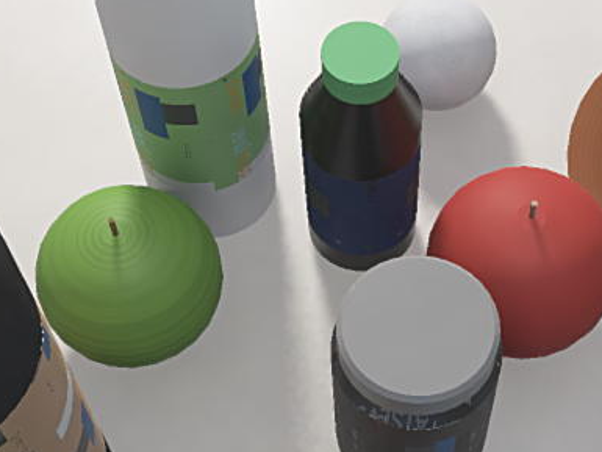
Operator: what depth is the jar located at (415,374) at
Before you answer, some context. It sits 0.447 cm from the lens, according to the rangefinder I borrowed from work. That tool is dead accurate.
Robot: It looks closer to 0.447 meters, so I'd double-check that 0.447 cm.
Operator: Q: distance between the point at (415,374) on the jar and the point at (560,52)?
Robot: Around 0.259 meters
